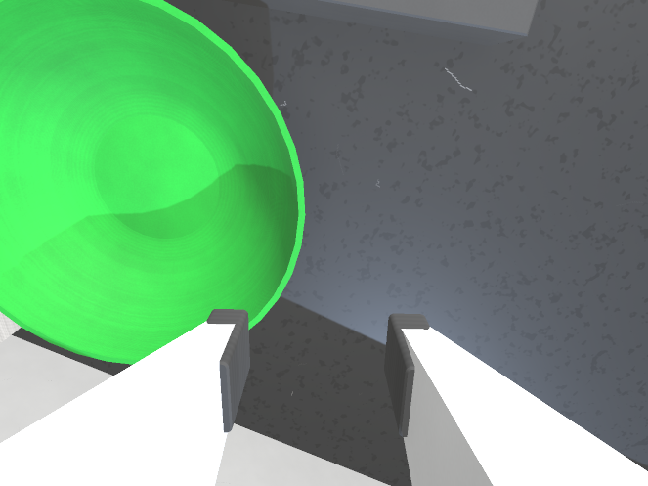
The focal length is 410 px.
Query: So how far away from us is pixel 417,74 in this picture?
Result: 21.6 cm
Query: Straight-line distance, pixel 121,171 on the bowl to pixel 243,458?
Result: 63.1 cm
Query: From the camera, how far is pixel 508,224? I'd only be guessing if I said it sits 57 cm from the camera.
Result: 24.6 cm
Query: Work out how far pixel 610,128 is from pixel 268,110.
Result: 18.9 cm
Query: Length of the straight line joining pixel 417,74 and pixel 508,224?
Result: 10.3 cm
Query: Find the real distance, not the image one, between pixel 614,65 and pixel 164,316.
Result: 27.9 cm
